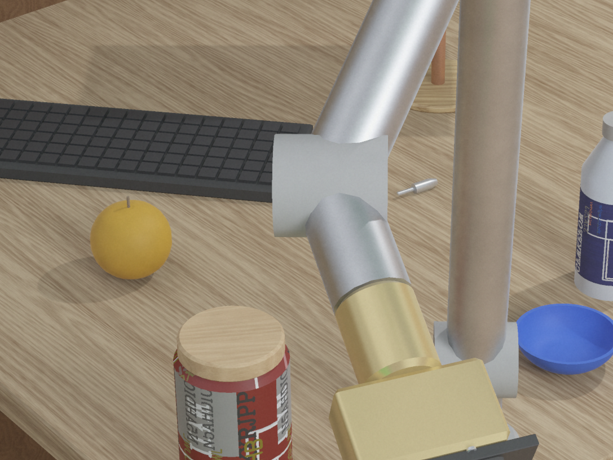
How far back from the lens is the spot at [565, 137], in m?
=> Approximately 1.881 m
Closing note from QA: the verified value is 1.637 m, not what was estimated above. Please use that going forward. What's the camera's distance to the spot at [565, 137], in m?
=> 1.637 m
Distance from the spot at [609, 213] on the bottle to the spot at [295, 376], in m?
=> Approximately 0.25 m
